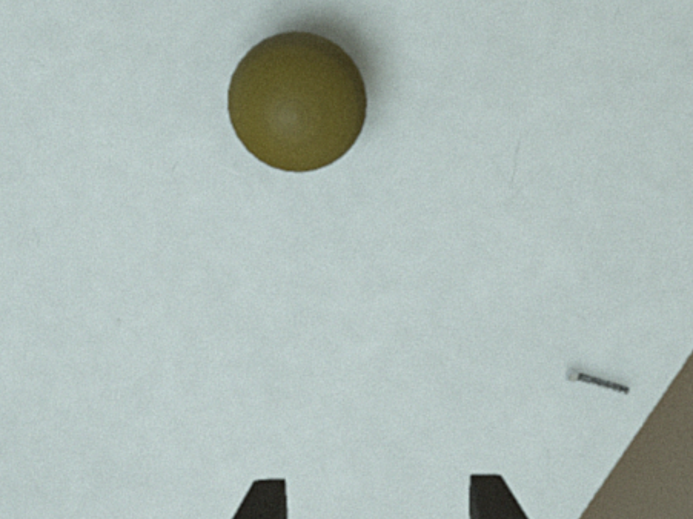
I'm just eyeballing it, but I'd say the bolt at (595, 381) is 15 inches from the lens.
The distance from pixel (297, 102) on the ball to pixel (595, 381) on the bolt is 9.7 inches.
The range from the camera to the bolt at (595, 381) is 20.6 inches.
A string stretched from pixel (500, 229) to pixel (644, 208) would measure 3.1 inches.
